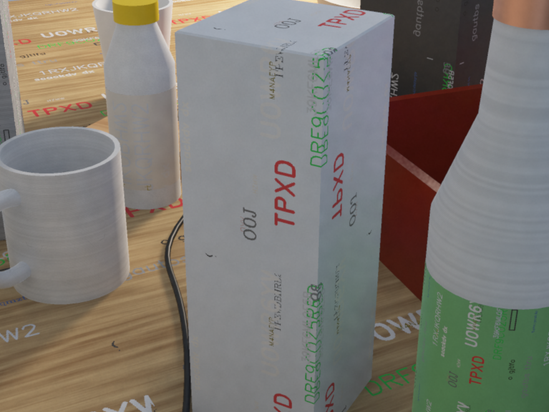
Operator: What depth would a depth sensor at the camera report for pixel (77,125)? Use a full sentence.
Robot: Pixel (77,125) has a depth from the camera of 78.9 centimetres.
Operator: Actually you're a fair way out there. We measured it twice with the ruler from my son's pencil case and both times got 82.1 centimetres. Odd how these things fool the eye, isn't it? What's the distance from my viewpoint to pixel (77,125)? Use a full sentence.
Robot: Seen from the camera, pixel (77,125) lies at a depth of 82.1 centimetres.
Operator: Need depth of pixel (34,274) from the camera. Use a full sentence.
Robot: The distance between the lens and pixel (34,274) is 55.7 centimetres.
